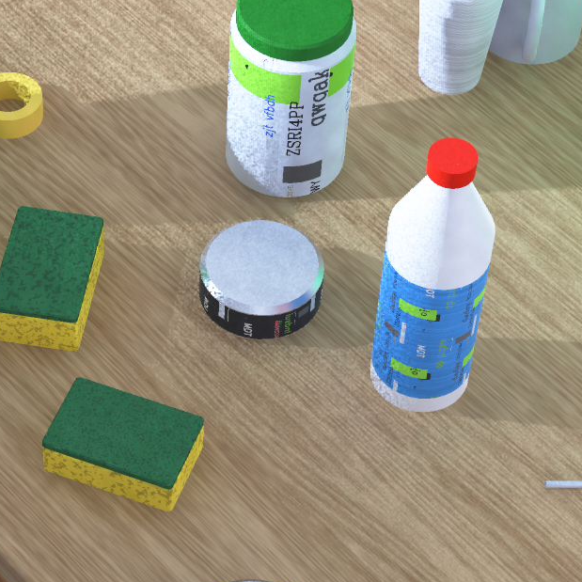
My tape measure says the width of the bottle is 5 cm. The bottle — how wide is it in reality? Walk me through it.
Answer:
True size ~ 5.0 cm, as given
Answer: 5.0 cm
